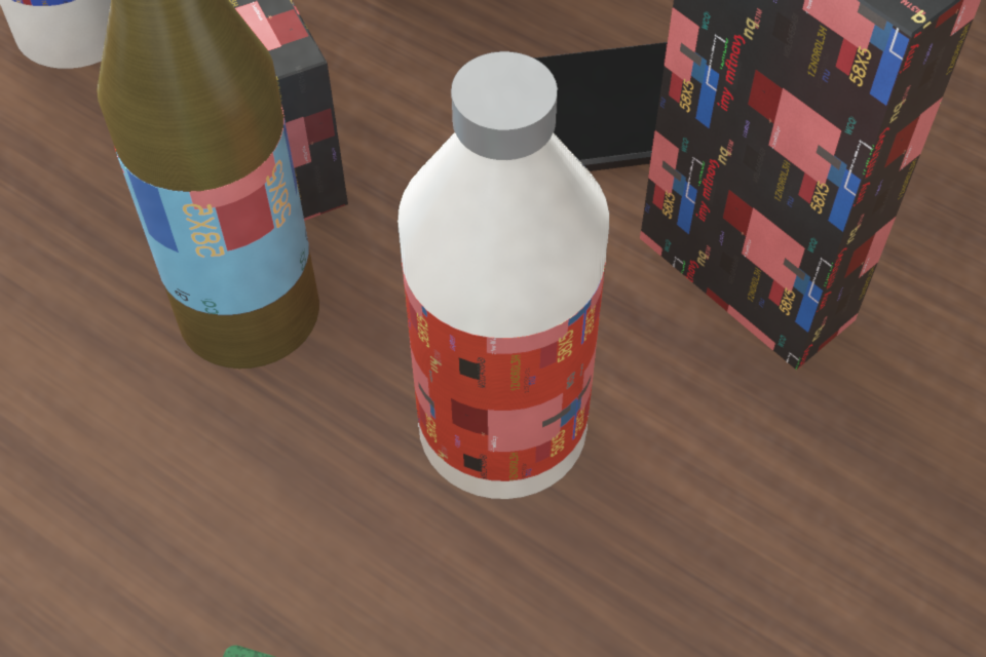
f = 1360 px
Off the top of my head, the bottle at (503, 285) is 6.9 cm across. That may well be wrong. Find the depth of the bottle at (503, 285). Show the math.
Real size ~ 6.4 cm
Edge pixels: (404, 275), (603, 275)
Size in the image = 603 - 404 = 199 px
Distance = focal length * real size / size in the image = 1360 * 6.4 / 199 = 43.7 cm
